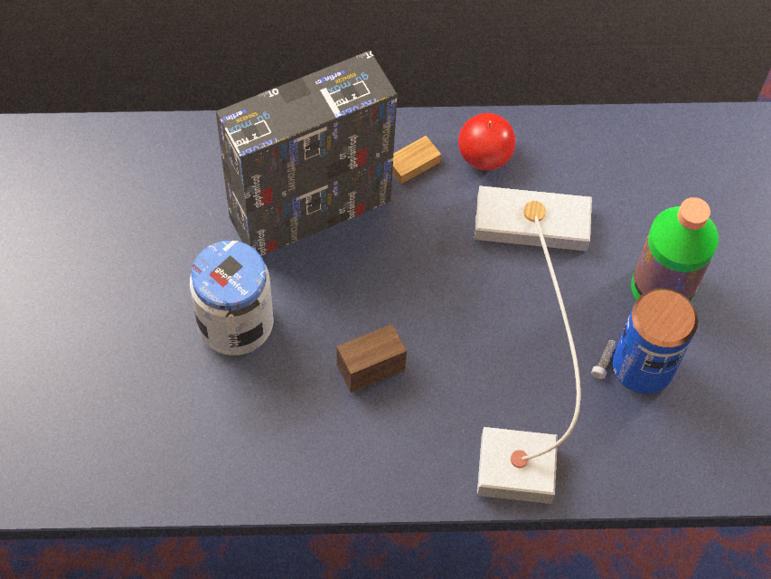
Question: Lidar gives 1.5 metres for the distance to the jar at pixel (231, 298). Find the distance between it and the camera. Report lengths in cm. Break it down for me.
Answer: Distance = 150.0 cm (from the question)
So the depth is 150.0 cm.
